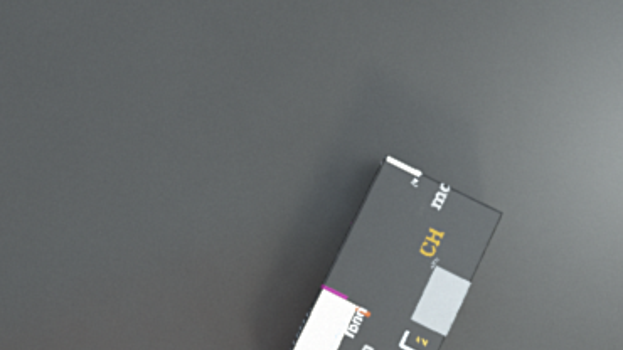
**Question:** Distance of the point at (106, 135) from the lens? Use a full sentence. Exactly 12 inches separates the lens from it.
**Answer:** The distance between the lens and the point at (106, 135) is 12 inches.

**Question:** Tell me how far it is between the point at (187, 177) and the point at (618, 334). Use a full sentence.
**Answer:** The 3D distance between the point at (187, 177) and the point at (618, 334) comes to 8.4 inches.

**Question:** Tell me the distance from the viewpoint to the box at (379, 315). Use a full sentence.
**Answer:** The box at (379, 315) has a depth from the camera of 10.1 inches.

